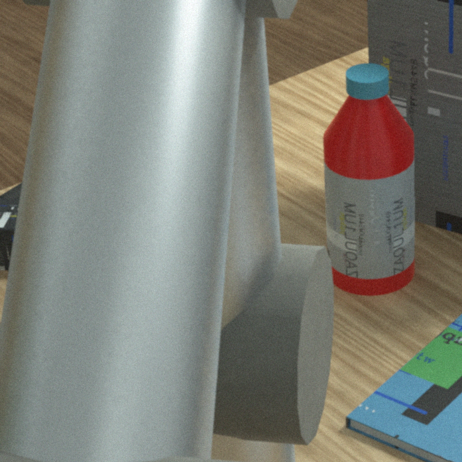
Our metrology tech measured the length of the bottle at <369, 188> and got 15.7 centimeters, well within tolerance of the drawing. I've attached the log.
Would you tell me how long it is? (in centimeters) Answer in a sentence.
The span of the bottle at <369, 188> along its longest direction is 15.7 centimeters.
